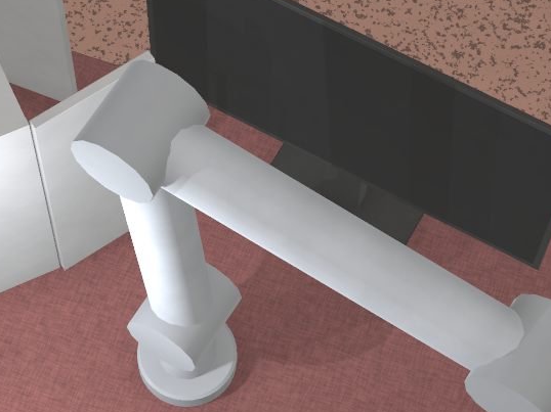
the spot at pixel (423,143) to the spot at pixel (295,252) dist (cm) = 43
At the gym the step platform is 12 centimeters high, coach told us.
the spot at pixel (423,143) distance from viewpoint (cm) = 226
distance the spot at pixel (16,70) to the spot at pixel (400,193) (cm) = 58
